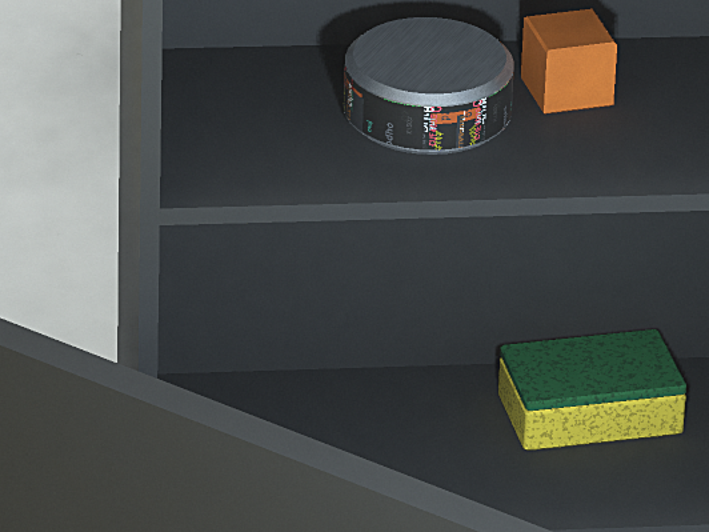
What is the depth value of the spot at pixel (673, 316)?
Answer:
The depth is 2.85 m.
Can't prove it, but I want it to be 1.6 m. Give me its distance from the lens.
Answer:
It's about 2.85 m away.
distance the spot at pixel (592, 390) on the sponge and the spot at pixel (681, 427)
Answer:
It's about 0.06 m.
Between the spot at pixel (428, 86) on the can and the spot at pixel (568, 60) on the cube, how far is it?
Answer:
Approximately 0.08 m.
